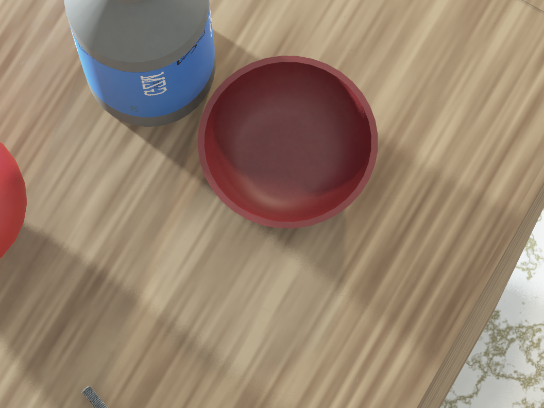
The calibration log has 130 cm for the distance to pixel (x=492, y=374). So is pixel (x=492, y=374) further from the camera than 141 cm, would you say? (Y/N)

N

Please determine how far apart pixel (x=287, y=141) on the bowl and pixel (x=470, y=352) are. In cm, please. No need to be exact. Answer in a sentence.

I get 51 cm.

